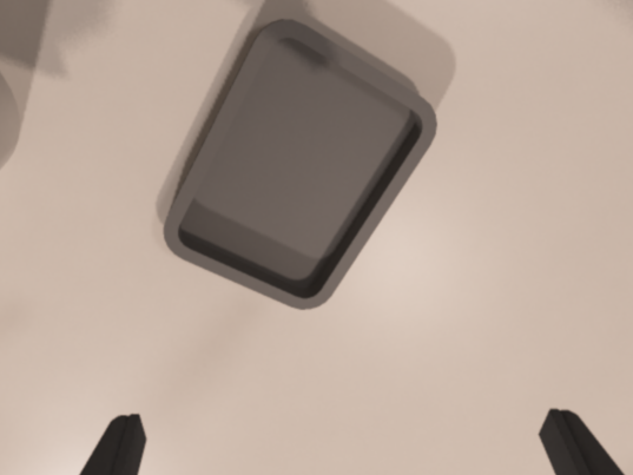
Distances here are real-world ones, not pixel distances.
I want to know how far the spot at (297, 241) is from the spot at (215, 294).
1.7 inches
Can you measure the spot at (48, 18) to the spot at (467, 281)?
7.6 inches
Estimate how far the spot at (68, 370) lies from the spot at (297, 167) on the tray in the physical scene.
5.4 inches
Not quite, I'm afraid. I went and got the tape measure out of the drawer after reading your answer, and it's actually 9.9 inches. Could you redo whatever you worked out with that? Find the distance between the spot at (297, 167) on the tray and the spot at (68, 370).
9.9 inches
